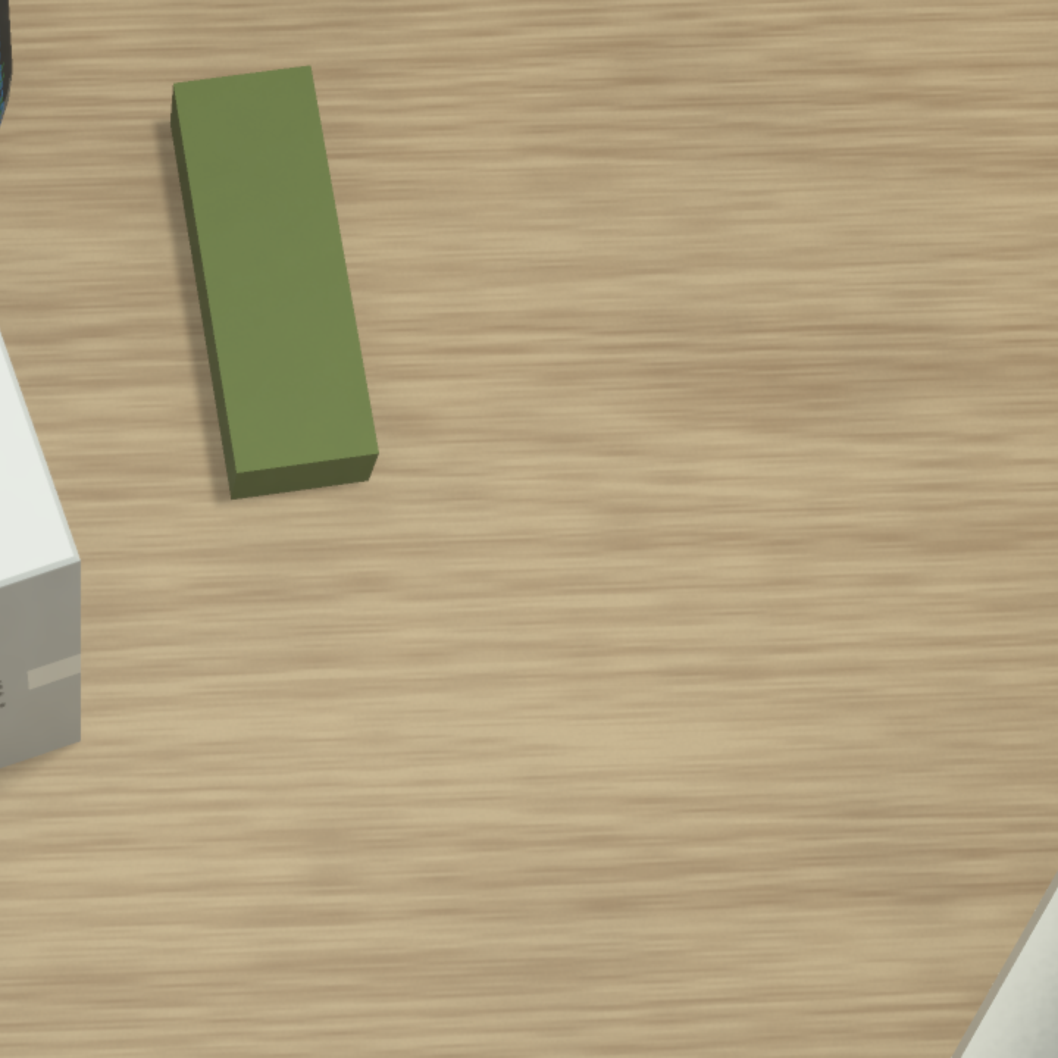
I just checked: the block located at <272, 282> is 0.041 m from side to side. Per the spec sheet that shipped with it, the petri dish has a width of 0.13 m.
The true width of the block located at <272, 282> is 0.041 m.
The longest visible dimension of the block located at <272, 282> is 0.118 m.
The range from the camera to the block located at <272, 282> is 0.767 m.
